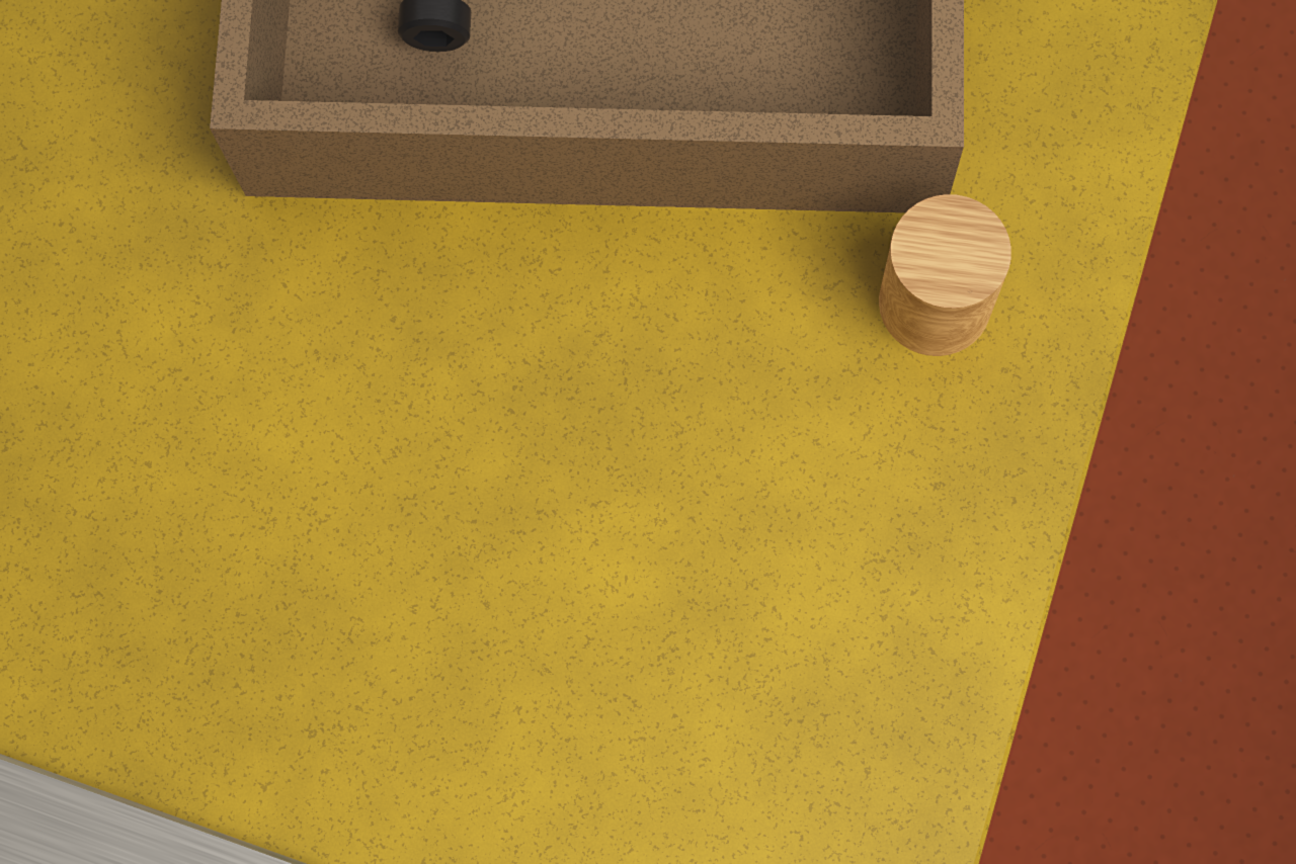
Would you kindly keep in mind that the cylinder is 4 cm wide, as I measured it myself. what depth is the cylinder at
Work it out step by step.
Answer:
True span = 4.0 cm, as given
Edge pixels: (887, 261), (999, 289)
Apparent span = √((999 − 887)² + (289 − 261)²) = 115 px
Focal length ≈ 2310 px
Depth = focal length × true span / apparent span = 2310 × 4.0 / 115 = 80.3 cm
